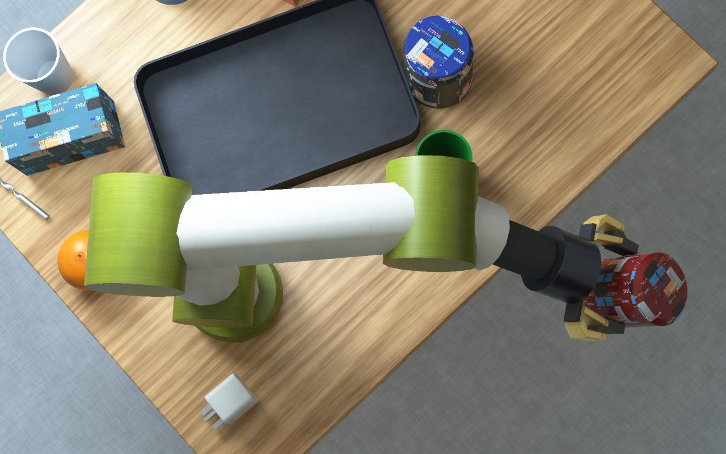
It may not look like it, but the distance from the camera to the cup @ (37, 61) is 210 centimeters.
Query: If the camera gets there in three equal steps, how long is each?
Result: 70 centimeters
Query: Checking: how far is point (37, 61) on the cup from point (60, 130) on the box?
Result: 18.3 centimeters
